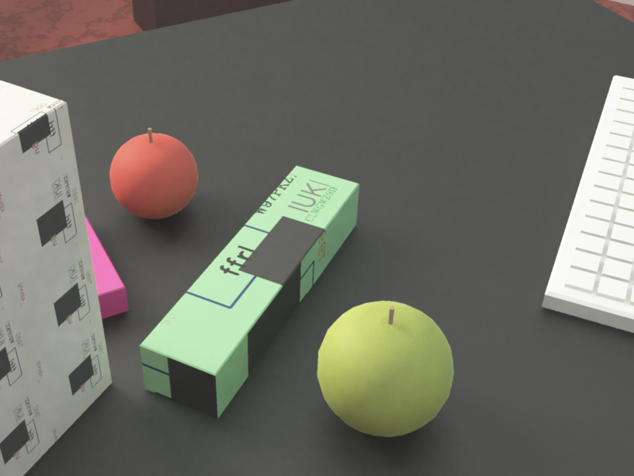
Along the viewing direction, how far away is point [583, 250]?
571 mm
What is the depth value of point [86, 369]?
460 mm
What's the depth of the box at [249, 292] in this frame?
500 mm
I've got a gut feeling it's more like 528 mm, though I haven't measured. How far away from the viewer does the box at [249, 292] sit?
500 mm
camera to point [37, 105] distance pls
373 mm
